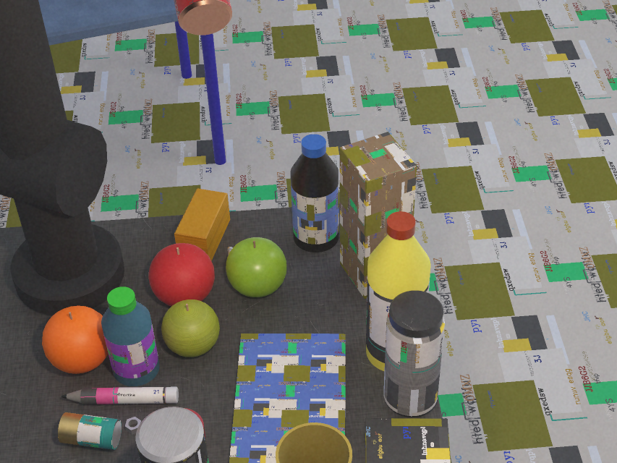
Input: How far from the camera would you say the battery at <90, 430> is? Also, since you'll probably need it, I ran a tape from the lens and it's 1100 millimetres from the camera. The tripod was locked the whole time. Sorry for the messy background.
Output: 1100 millimetres.
